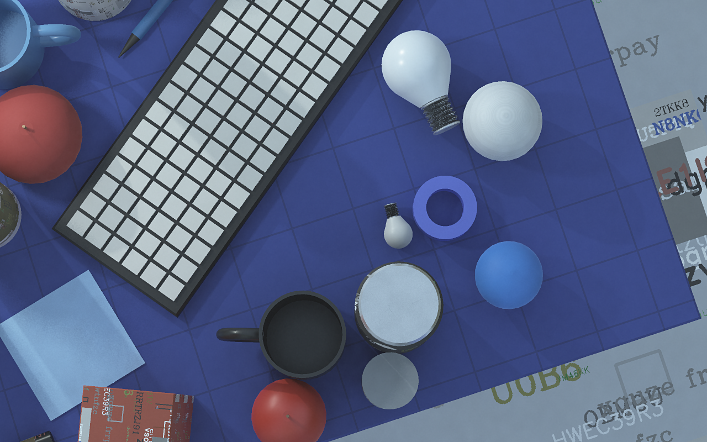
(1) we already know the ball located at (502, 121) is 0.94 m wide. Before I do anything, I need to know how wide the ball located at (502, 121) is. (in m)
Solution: 0.94 m can't be right. It looks like about 0.07 m.
